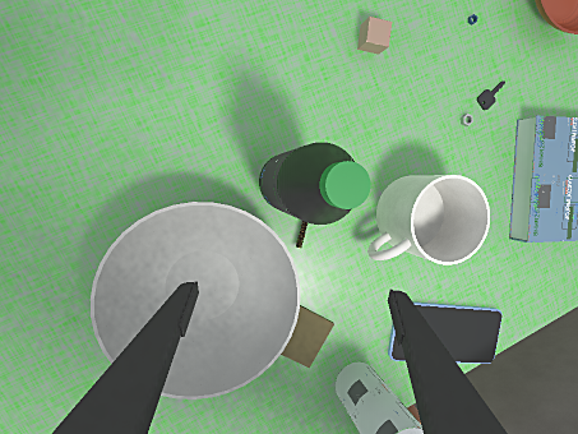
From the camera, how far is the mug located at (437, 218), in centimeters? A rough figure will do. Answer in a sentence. It's roughly 46cm from the lens.
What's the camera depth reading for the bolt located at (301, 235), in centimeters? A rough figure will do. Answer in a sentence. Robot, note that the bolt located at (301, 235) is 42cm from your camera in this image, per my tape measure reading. You said it's 42cm.
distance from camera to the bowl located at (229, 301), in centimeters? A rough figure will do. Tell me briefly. Depth: 42cm.
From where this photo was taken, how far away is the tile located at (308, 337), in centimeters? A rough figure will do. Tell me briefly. 44cm.
